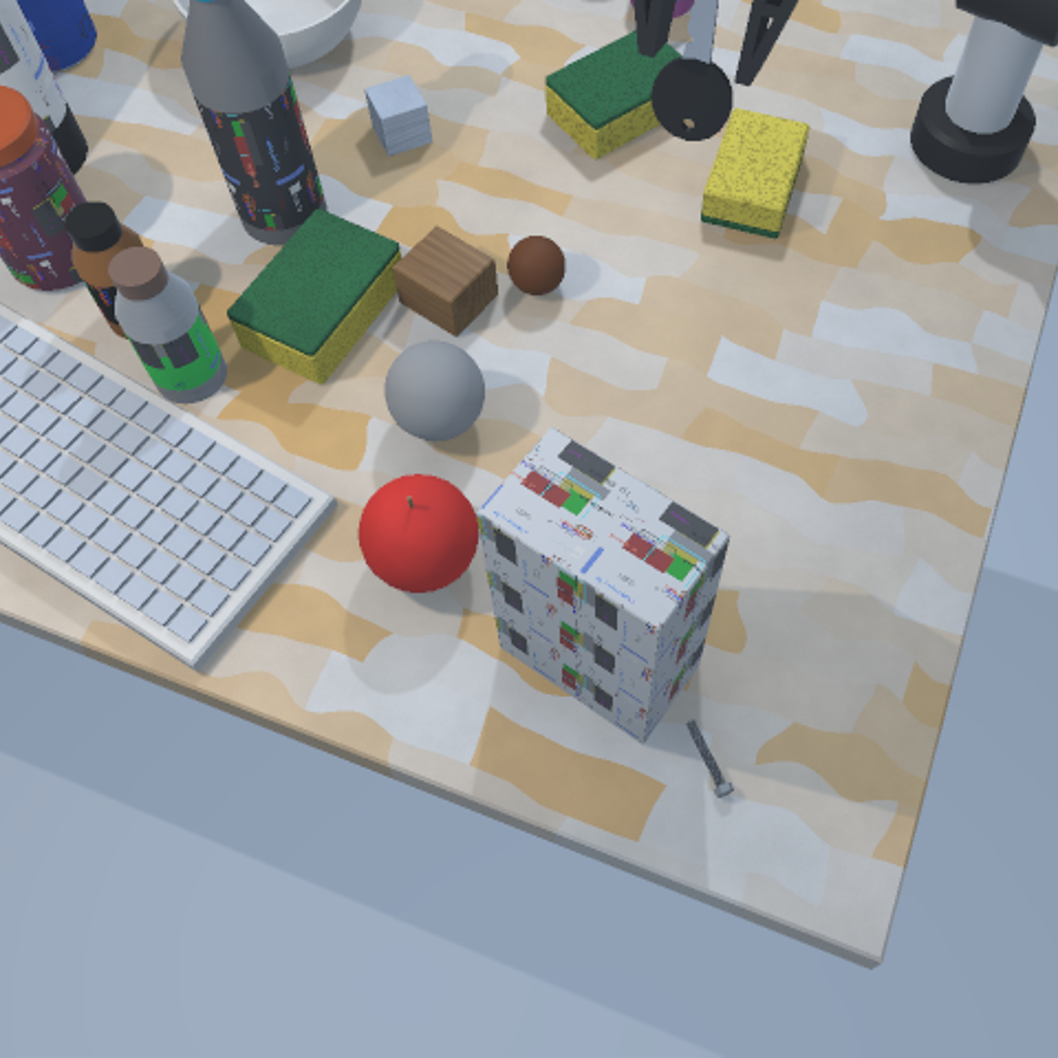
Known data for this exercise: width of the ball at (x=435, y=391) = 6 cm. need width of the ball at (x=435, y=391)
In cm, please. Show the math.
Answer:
Actual size = 6.0 cm, as given
There's nothing to calculate: the width is 6.0 cm.
